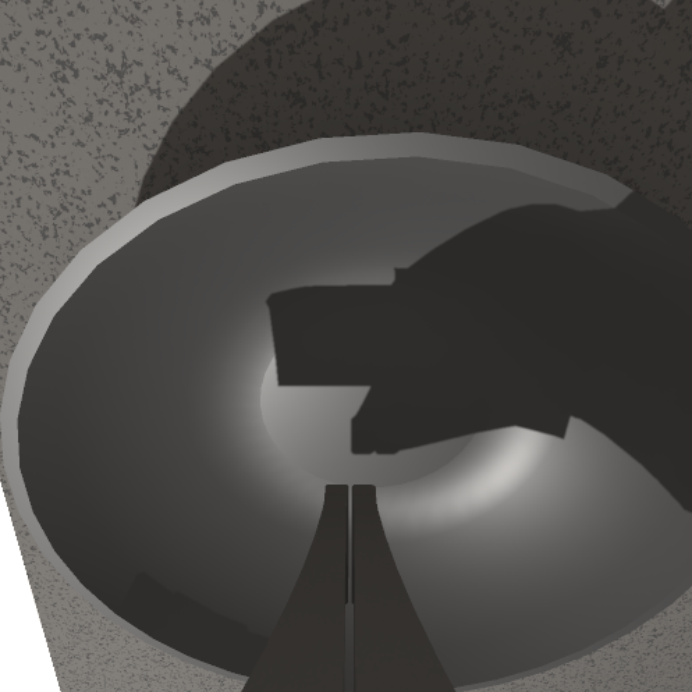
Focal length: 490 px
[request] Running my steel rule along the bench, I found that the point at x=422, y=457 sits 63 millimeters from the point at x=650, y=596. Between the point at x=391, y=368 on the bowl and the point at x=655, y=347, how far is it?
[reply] approx. 58 millimeters
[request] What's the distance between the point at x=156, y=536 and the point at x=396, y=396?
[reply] approx. 74 millimeters
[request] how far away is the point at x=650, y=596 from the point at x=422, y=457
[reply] 63 millimeters
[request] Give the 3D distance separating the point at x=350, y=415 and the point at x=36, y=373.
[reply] approx. 77 millimeters
